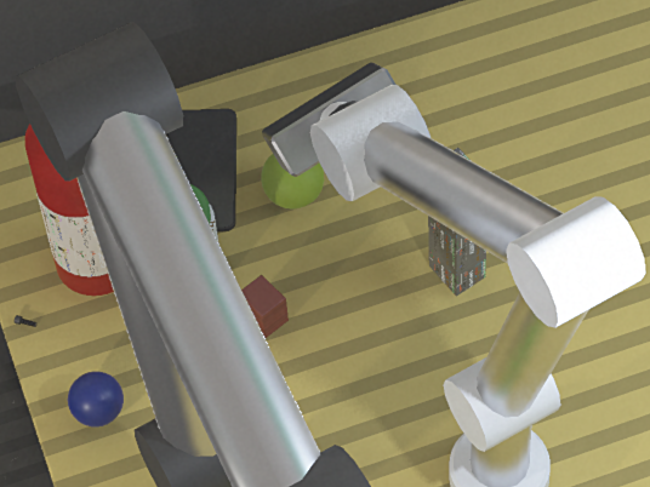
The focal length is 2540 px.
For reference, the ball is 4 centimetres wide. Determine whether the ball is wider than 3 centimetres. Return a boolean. true
